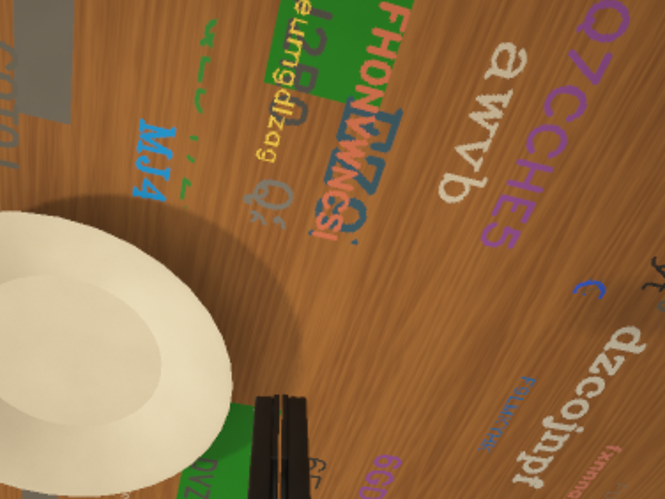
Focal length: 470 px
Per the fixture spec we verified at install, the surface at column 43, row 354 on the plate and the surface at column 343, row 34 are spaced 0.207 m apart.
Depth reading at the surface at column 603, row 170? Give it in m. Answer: 0.22 m
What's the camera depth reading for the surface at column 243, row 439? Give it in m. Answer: 0.271 m
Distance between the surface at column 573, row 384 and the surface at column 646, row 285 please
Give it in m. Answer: 0.067 m
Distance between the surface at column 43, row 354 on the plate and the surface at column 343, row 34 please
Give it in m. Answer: 0.207 m
